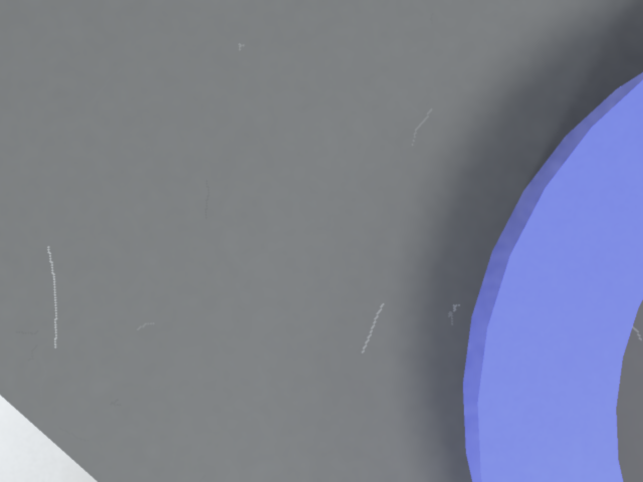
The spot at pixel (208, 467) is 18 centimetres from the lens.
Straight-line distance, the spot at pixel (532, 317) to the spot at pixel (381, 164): 2.7 centimetres.
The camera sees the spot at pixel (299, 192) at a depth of 18 centimetres.
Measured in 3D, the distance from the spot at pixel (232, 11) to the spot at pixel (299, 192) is 2 centimetres.
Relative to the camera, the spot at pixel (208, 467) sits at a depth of 18 centimetres.
